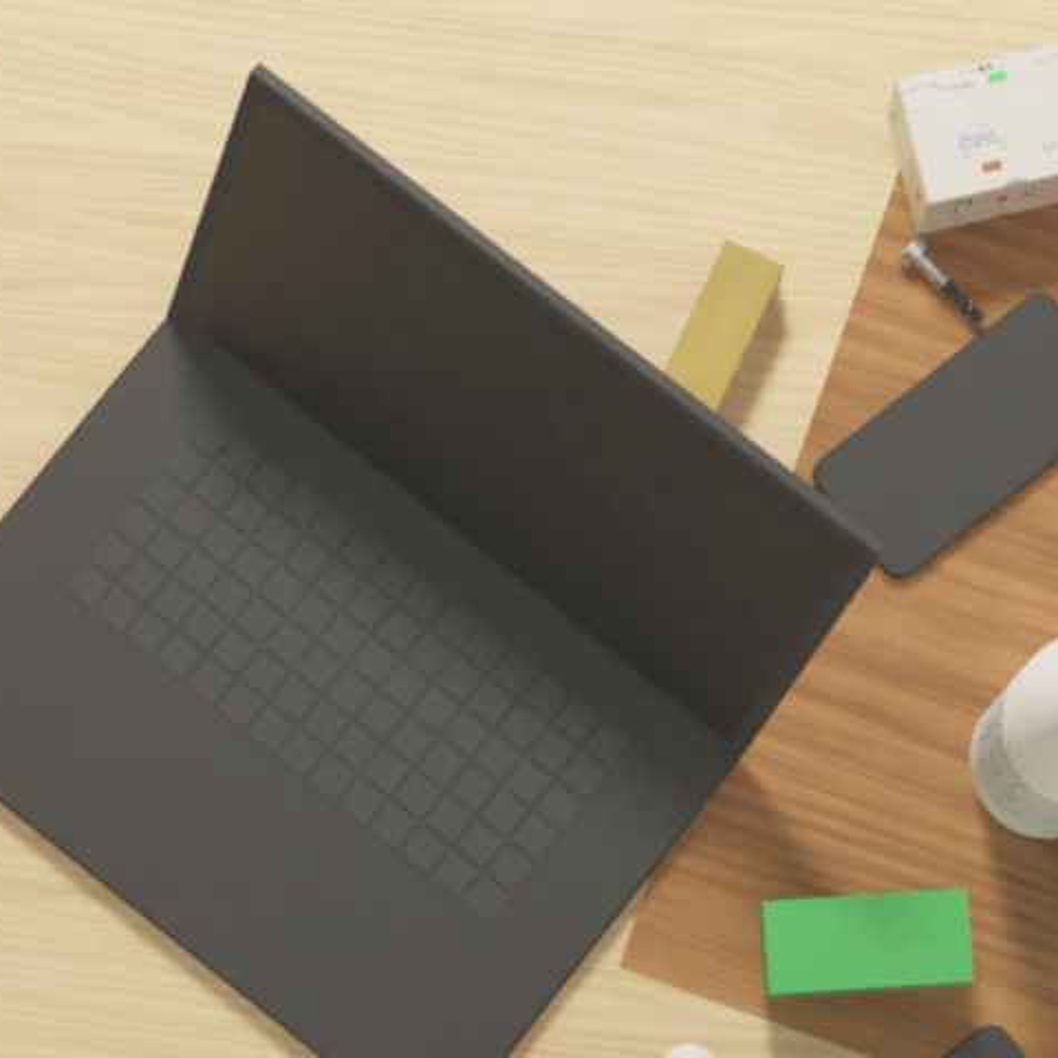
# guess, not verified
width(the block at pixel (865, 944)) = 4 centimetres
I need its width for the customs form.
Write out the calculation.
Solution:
Depth ≈ 199.6 cm
Edges: (862, 895), (868, 990)
Apparent size = √((868 - 862)² + (990 - 895)²) = 95 px
Focal length ≈ 4230 px
True size = depth × apparent size / focal length = 199.6 × 95 / 4230 = 4.5 cm
